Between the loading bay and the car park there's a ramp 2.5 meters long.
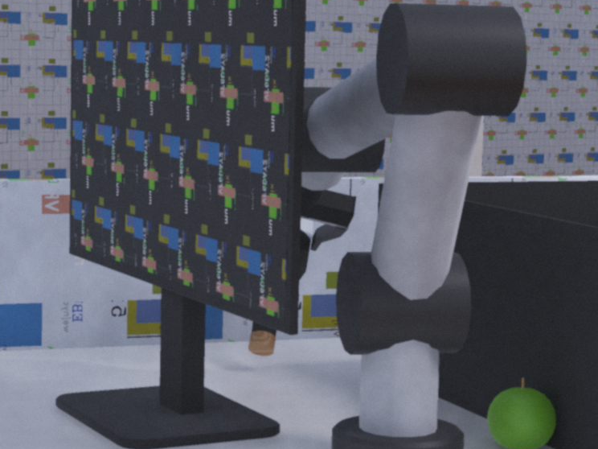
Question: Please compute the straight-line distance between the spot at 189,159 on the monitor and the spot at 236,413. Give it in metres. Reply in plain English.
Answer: Somewhere around 0.27 meters.

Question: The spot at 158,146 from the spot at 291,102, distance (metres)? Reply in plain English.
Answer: Just about 0.29 meters.

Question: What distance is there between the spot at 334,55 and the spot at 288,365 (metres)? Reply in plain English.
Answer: Roughly 3.46 meters in a straight line.

